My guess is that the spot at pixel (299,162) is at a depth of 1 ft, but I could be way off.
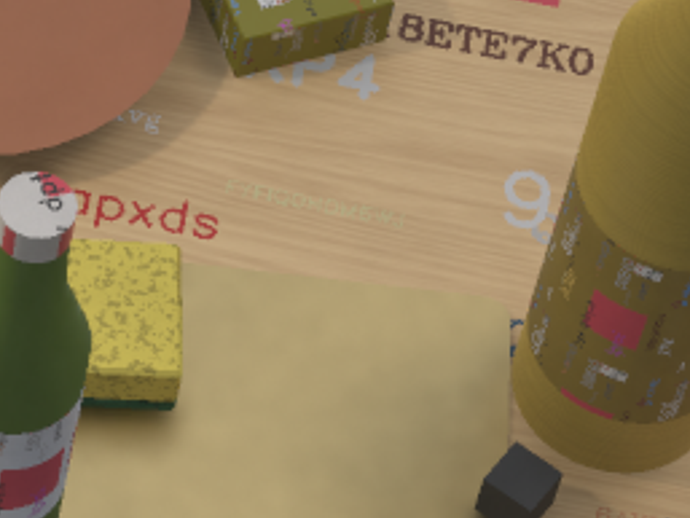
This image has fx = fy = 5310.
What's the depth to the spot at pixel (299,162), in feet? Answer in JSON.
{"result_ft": 7.5}

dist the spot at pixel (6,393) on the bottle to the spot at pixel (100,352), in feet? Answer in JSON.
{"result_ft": 0.5}

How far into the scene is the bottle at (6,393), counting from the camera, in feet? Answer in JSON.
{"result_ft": 6.7}

